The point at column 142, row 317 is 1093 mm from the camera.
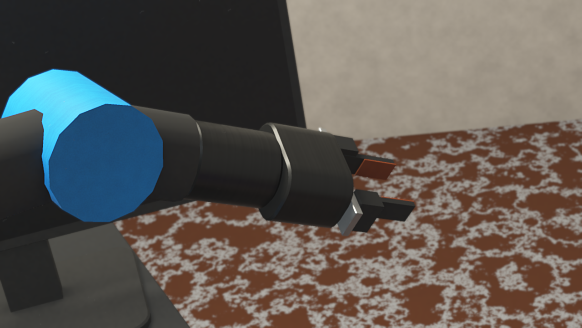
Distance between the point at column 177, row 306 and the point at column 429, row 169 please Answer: 831 mm
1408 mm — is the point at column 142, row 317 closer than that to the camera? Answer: yep
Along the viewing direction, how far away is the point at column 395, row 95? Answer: 3166 mm
